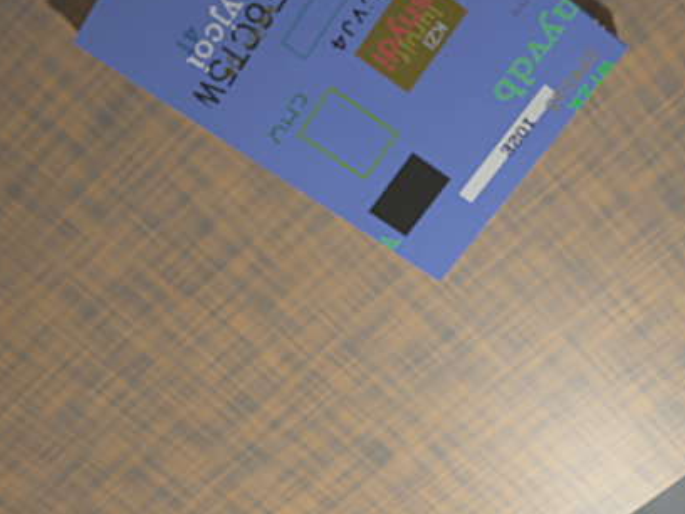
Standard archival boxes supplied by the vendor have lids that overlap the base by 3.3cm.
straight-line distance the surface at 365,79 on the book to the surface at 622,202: 16cm
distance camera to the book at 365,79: 39cm
